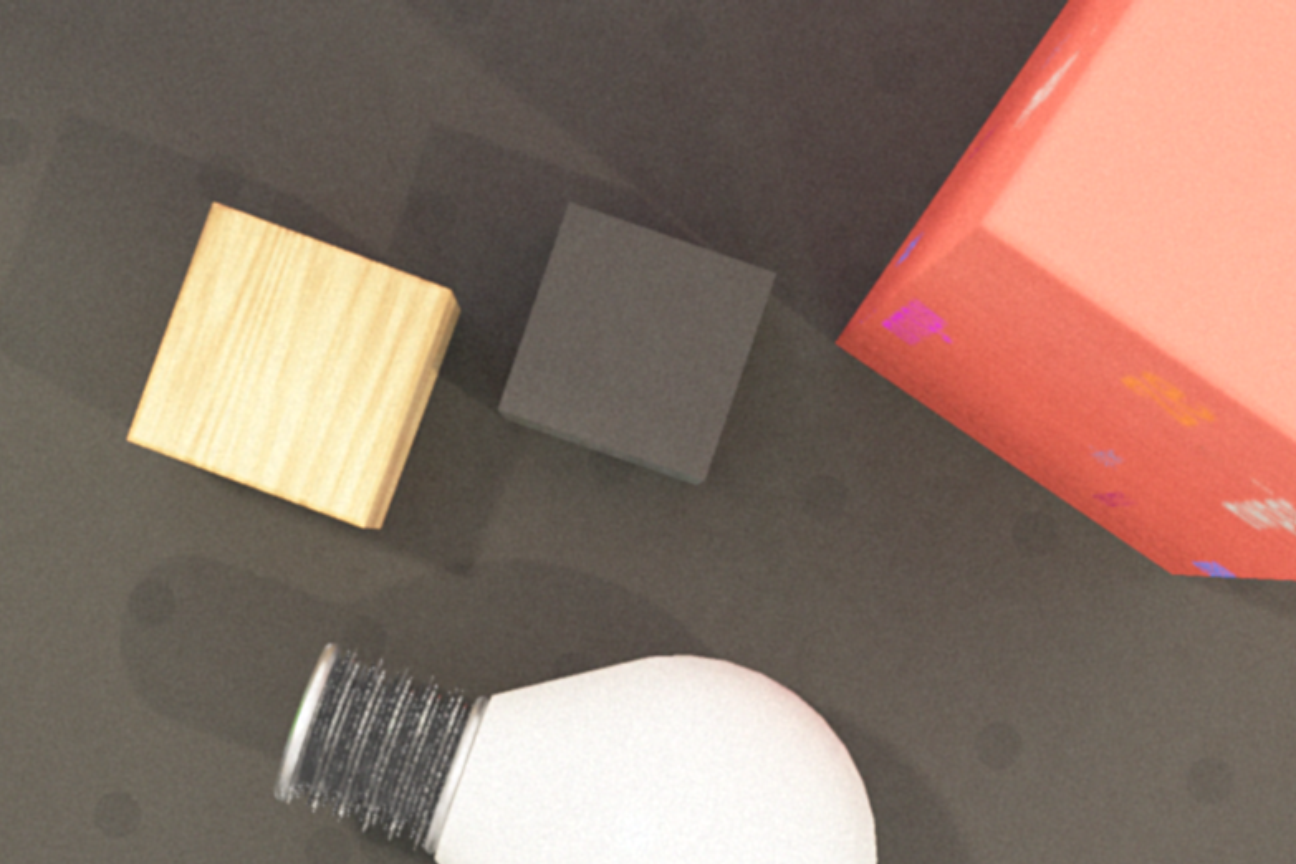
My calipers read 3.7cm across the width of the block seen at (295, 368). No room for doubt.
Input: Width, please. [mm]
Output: 37 mm
